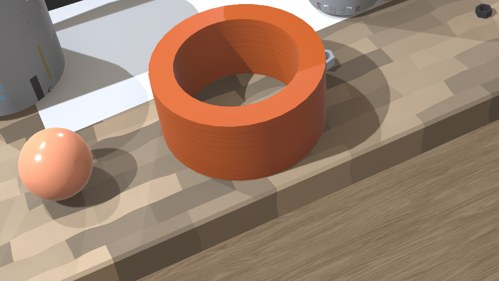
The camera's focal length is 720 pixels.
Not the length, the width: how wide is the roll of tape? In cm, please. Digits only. 10
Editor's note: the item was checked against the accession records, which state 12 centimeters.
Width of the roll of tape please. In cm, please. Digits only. 12
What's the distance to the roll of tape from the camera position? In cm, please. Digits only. 47.2
